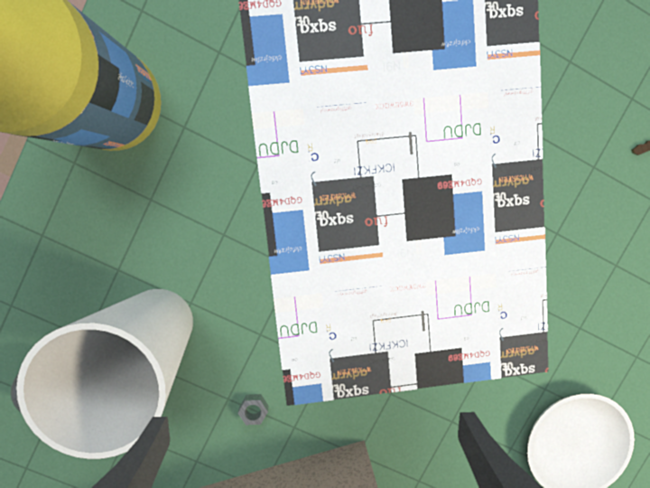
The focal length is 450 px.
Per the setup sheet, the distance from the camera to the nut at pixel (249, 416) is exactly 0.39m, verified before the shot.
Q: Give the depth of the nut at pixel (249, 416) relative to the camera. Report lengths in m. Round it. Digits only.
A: 0.39
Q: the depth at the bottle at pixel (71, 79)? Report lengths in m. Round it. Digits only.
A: 0.22
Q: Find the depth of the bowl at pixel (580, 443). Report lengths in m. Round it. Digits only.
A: 0.42
